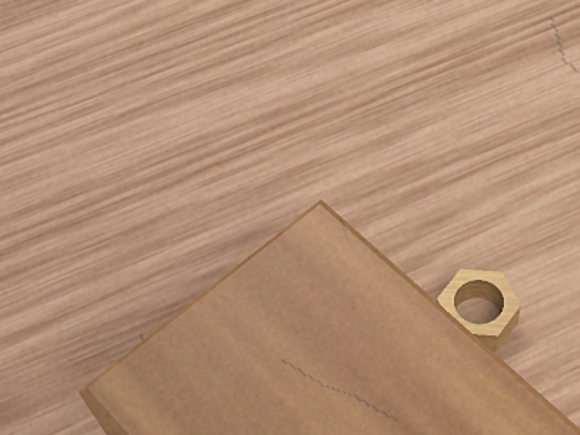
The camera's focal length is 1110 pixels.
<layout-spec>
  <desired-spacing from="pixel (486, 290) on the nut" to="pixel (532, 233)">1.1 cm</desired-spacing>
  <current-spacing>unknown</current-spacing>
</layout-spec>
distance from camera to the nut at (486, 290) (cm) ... 19.8
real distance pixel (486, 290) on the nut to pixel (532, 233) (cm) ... 1.7
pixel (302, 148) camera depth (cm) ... 22.3
